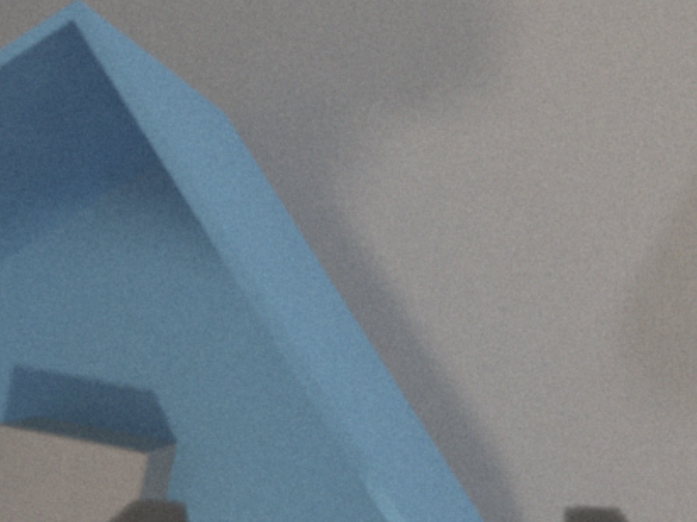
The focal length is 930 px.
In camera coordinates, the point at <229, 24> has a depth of 8.6 inches.
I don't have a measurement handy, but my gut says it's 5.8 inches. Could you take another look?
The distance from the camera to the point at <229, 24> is 8.6 inches.
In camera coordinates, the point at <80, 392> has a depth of 8.5 inches.
